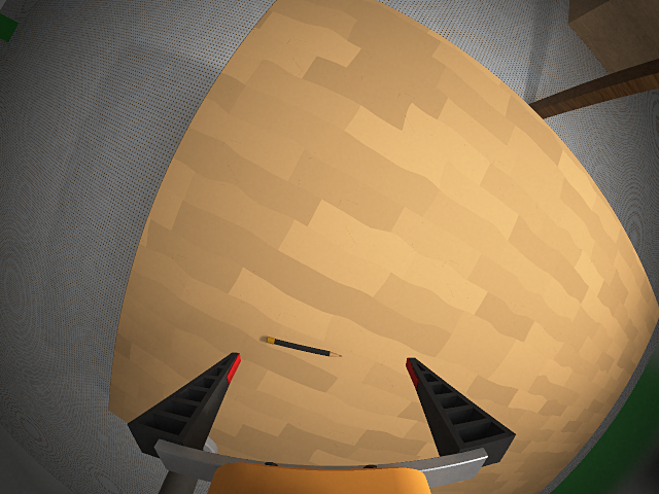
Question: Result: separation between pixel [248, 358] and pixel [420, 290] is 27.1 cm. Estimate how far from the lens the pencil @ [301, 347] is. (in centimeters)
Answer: ~37 cm

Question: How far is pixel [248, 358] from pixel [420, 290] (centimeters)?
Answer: 27.1 cm

